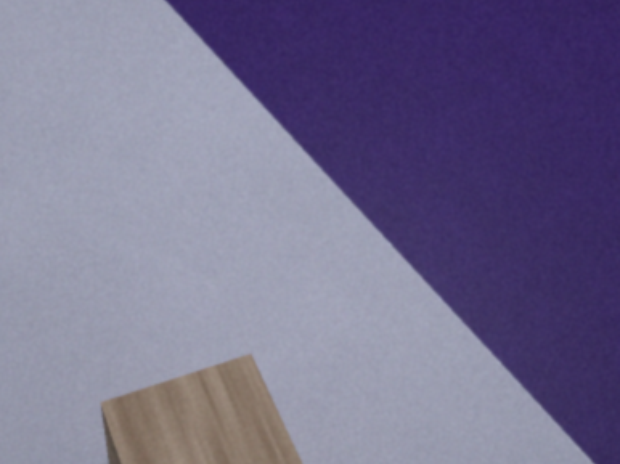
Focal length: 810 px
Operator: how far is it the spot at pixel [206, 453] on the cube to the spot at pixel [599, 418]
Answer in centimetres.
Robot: 115.6
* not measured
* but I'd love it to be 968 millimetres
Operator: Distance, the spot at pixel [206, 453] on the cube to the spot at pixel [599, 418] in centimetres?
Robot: 115.6
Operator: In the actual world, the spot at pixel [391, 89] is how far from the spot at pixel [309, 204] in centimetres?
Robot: 136.4
